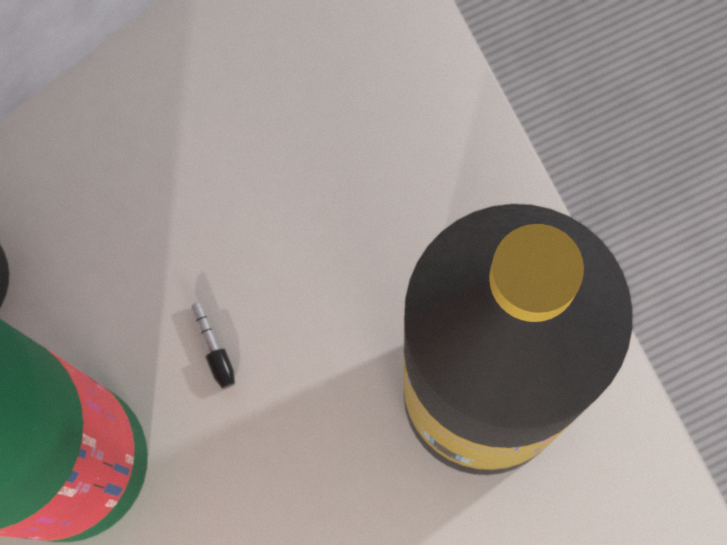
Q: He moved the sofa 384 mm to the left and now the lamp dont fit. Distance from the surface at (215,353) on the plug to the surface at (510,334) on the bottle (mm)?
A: around 305 mm
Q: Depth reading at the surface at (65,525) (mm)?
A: around 659 mm
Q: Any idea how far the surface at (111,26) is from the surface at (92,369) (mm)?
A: around 199 mm
